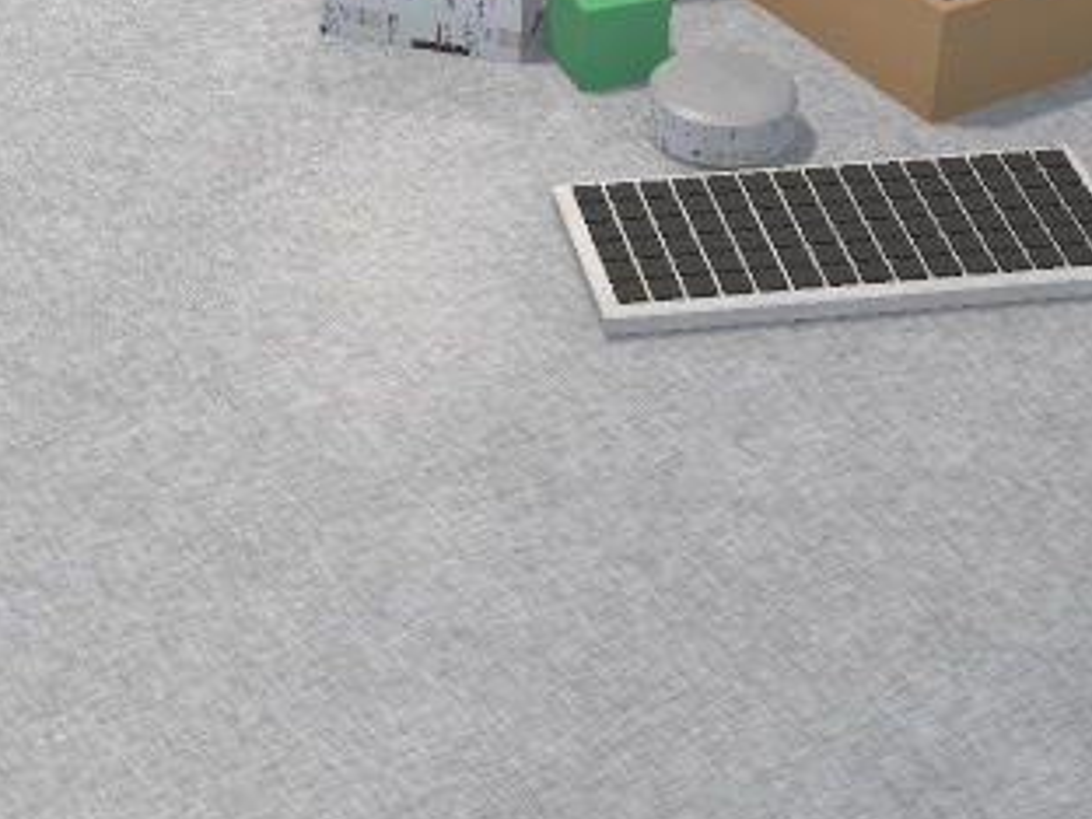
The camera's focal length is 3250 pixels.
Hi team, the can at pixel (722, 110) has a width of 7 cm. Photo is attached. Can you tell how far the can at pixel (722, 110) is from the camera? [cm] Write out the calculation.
Physical size = 7.0 cm (your figure)
Opposite edges: (649, 108), (796, 108)
Apparent size = 796 - 649 = 147 px
Distance from the camera = focal length × physical size / apparent size = 3250 × 7.0 / 147 = 154.8 cm
